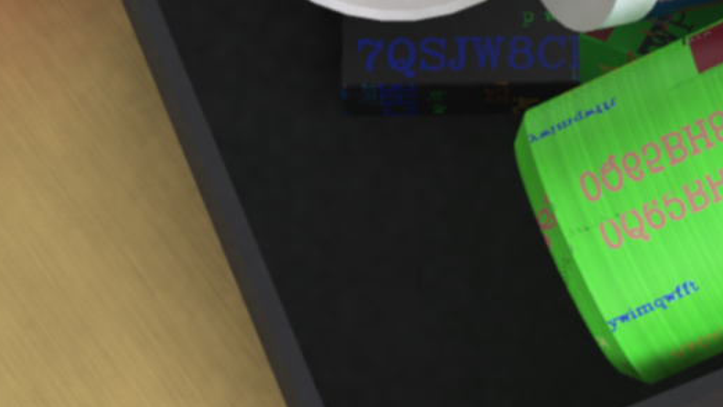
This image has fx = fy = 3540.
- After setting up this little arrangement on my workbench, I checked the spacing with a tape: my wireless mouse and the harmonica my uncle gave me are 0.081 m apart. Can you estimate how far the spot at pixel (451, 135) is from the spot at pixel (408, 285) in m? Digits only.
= 0.055
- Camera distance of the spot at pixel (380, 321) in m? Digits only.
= 1.179
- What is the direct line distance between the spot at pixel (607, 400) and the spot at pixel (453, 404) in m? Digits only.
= 0.051
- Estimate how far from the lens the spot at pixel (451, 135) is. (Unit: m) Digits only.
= 1.2
